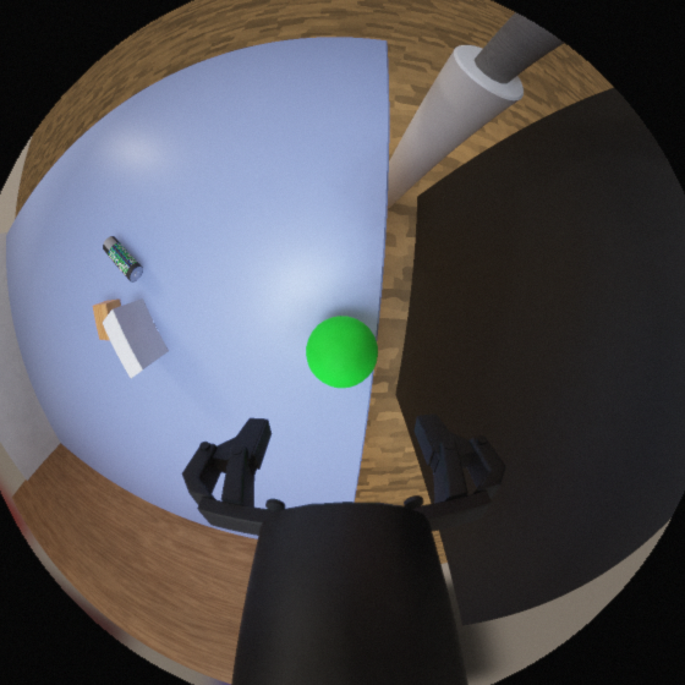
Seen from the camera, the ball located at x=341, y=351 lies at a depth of 15.4 cm.
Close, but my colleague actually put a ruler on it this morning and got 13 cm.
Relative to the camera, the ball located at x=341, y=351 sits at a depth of 13 cm.
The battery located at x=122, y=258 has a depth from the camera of 13.1 cm.
